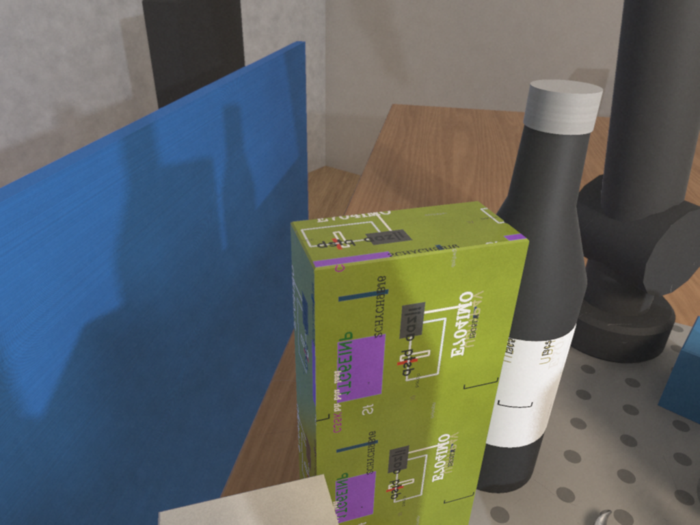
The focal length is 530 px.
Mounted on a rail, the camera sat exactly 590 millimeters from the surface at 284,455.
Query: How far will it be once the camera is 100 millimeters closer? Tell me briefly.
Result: That comes to 490 millimeters.
